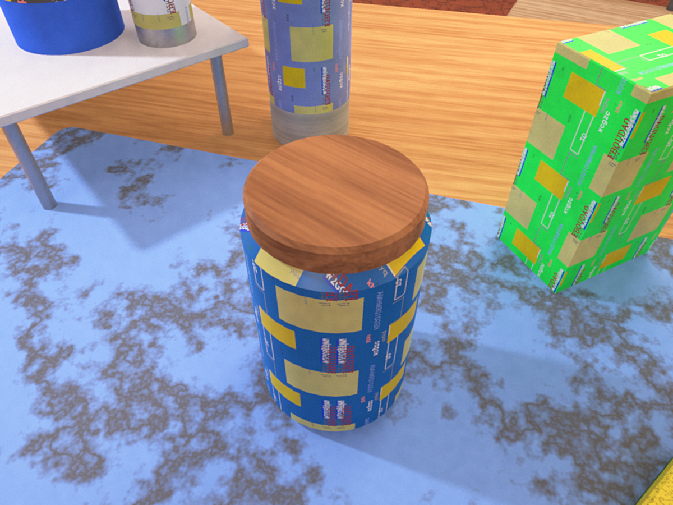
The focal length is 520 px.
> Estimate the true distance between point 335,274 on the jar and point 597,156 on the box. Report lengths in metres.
0.191 m.
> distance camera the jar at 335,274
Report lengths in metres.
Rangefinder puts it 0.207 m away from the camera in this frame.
0.207 m.
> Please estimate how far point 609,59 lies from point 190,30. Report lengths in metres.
0.319 m.
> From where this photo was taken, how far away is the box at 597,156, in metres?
0.303 m.
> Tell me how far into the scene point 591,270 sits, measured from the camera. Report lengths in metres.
0.375 m.
